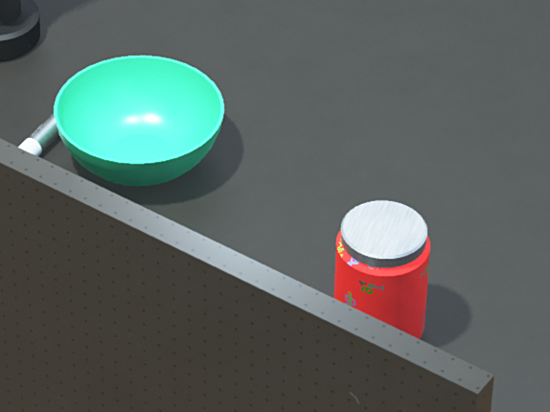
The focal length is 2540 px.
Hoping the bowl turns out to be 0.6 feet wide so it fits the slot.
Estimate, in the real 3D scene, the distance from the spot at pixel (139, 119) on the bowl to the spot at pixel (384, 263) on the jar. 1.4 feet
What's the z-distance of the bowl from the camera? 8.6 feet
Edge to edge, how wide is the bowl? 0.5 feet
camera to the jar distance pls 7.5 feet
